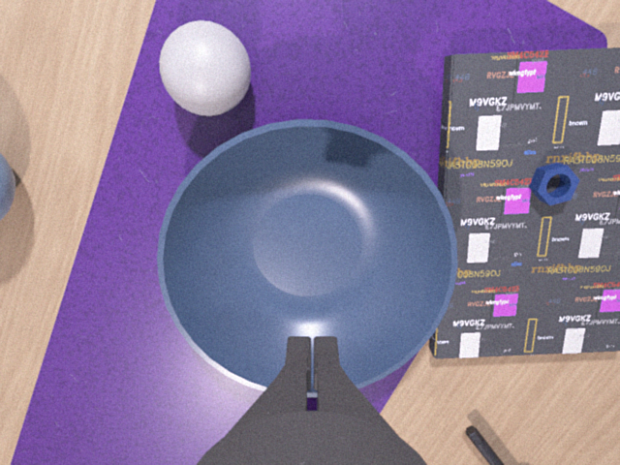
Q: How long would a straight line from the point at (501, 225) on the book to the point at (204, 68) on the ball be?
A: Roughly 17.8 cm.
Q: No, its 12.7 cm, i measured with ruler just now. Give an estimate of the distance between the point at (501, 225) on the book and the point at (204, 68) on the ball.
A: 12.7 cm.
